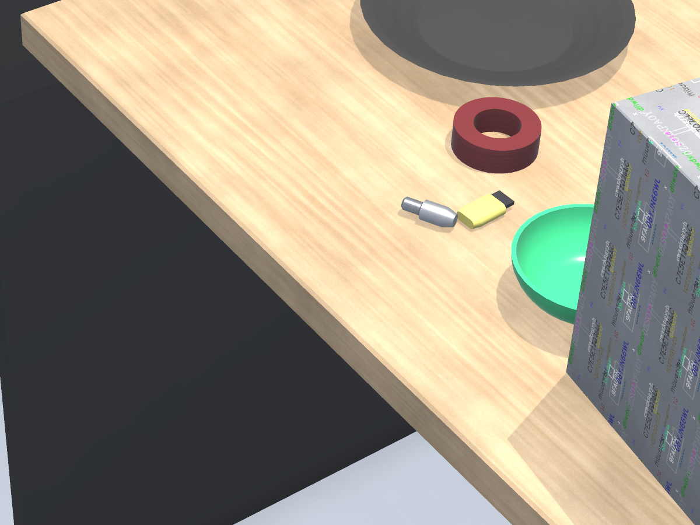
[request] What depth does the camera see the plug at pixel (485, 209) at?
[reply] ~1251mm.
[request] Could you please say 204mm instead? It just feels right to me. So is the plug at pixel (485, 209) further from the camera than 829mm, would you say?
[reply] Yes.
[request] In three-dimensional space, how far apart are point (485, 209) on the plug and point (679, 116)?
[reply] ~251mm.
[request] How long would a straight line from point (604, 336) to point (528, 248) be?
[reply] ~124mm.
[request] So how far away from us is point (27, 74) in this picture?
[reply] ~1508mm.
